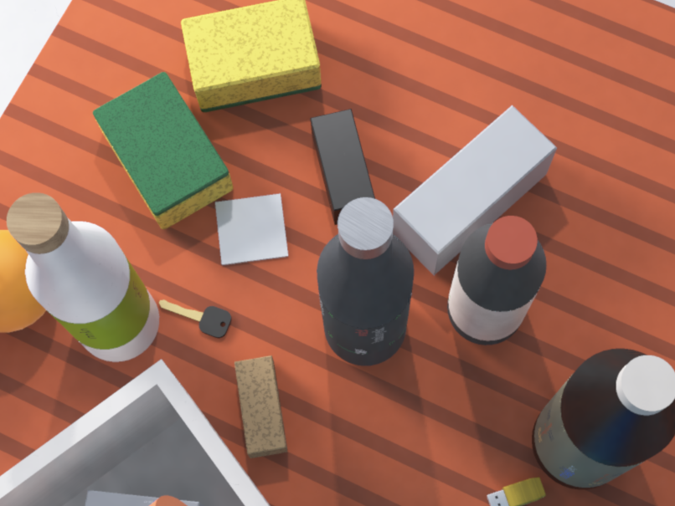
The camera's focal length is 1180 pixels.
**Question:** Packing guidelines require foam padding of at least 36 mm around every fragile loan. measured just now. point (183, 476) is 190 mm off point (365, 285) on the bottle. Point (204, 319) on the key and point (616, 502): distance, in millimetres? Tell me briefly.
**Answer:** Straight line: 263 mm.

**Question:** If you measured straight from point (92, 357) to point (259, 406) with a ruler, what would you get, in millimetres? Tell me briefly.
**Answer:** It comes to 109 mm.

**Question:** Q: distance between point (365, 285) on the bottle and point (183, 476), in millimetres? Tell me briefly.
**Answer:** You said it's 190 mm.

